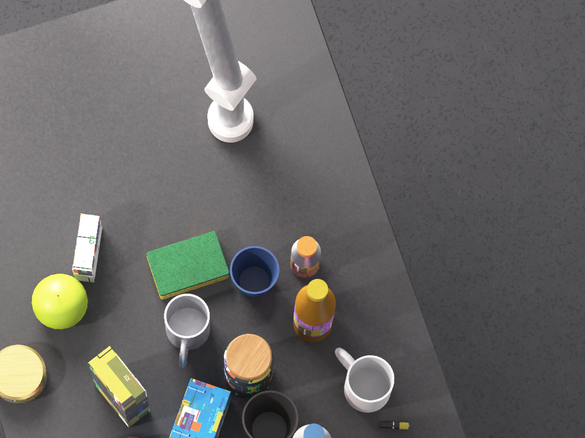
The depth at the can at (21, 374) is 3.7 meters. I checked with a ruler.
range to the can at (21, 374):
3.7 meters
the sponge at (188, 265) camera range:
3.75 meters
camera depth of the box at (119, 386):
3.56 meters
